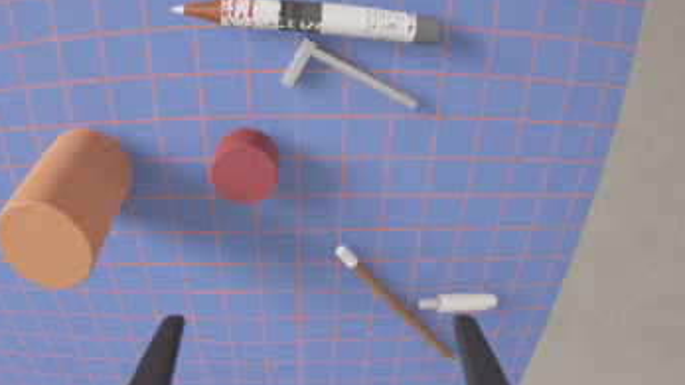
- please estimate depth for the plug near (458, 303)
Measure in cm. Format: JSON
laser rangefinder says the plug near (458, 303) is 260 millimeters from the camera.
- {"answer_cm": 26}
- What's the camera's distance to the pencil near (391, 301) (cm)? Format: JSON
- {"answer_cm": 25.9}
